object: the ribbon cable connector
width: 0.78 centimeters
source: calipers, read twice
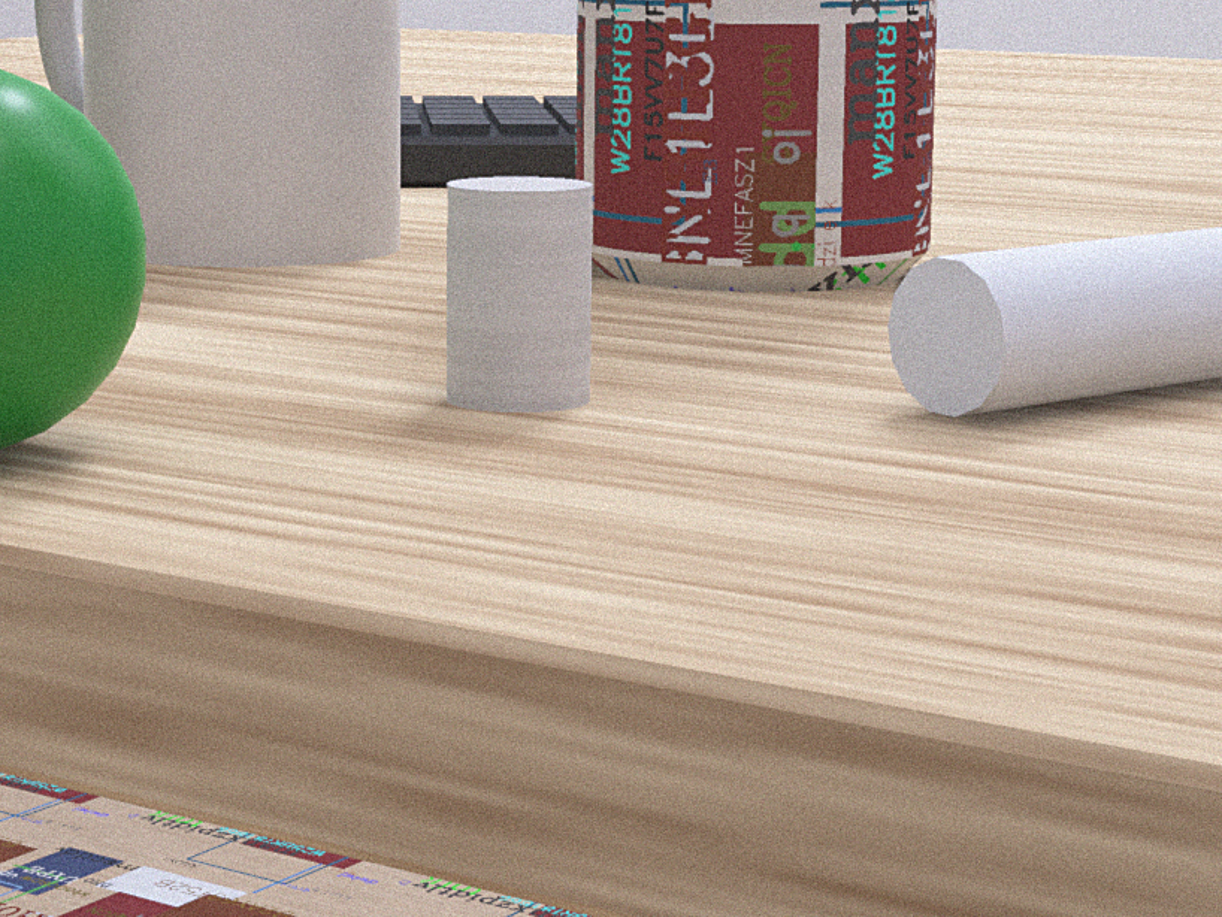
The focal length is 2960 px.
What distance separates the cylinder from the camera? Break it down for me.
True span ≈ 2.3 cm
Edges: (447, 294), (590, 294)
Span in pixels = 590 − 447 = 143 px
Distance = focal length × true span / span in pixels = 2960 × 2.3 / 143 = 47.6 cm
